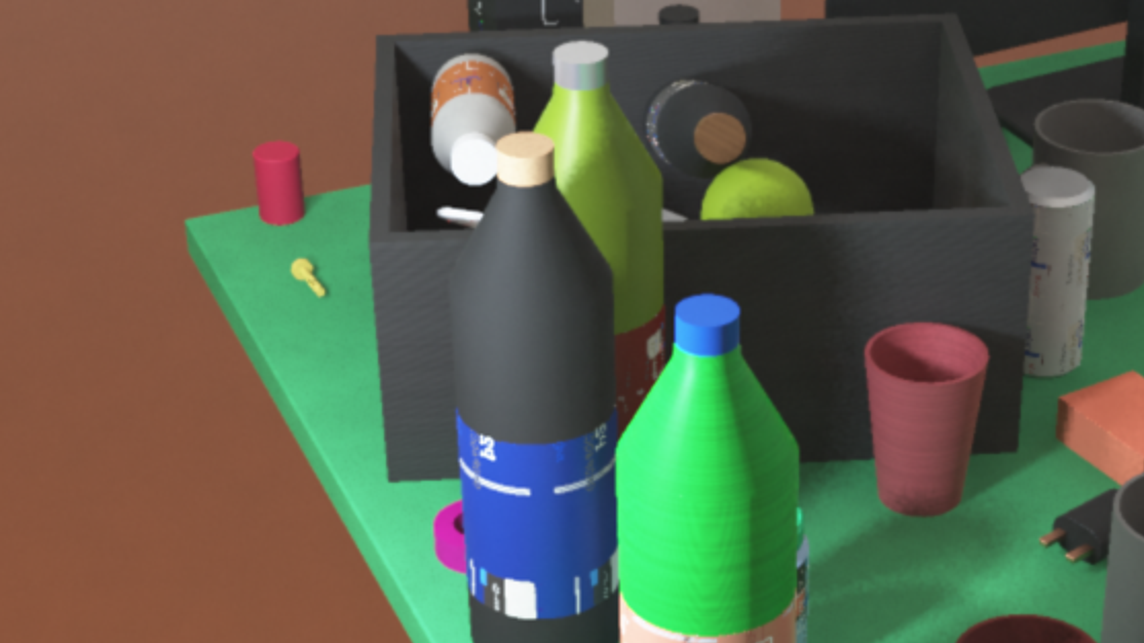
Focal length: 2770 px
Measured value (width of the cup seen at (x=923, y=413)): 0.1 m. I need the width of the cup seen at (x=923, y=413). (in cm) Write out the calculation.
Real size ~ 10.0 cm (as stated)
No estimate is needed, so the answer is 10.0 cm.
